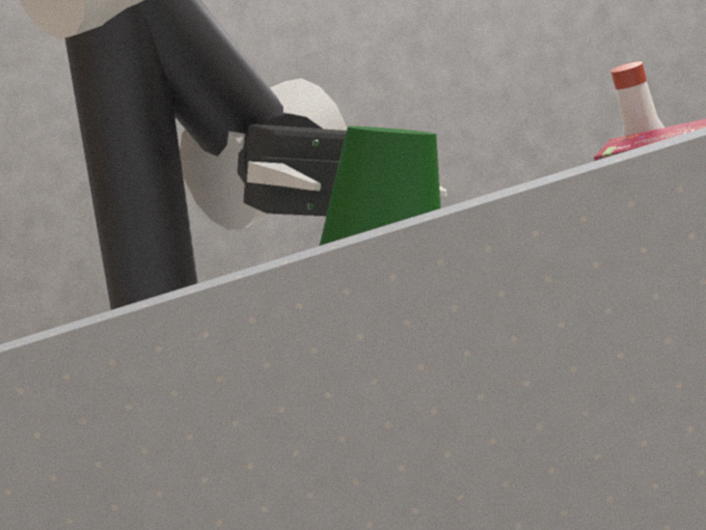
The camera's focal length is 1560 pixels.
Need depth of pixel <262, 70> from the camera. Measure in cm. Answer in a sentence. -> I'd say 431.6 cm.
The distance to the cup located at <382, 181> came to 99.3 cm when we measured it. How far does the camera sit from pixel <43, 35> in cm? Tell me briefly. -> 431.5 cm.
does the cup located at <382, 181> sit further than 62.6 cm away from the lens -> yes
